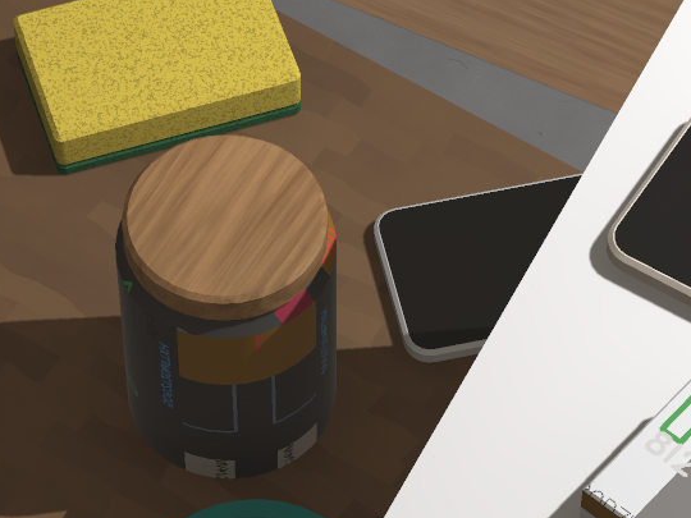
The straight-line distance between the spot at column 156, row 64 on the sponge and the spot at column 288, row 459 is 188 mm.
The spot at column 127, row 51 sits 1517 mm from the camera.
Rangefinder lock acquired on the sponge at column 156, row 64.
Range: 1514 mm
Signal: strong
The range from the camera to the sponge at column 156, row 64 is 1514 mm.
